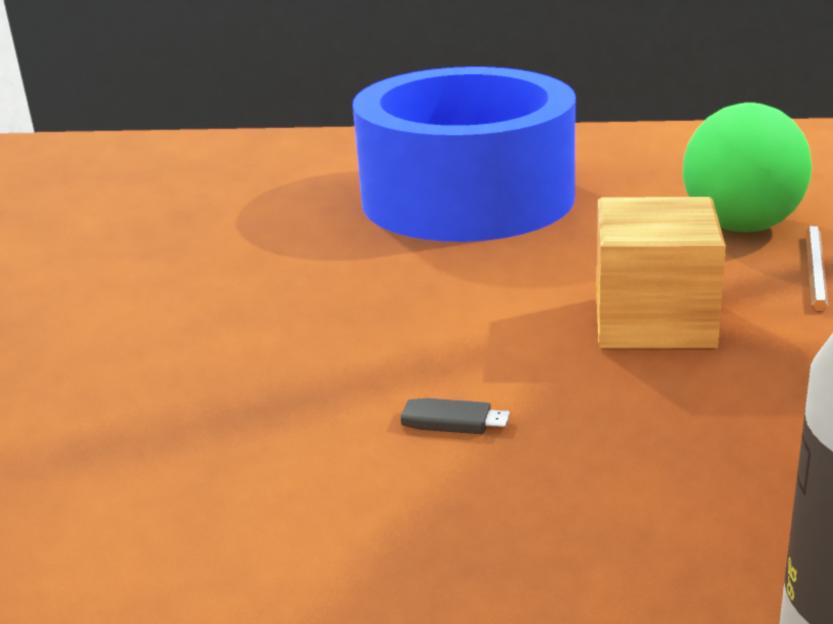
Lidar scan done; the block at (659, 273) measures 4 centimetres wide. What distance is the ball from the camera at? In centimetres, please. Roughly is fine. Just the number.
45
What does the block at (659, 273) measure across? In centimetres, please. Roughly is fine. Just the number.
4
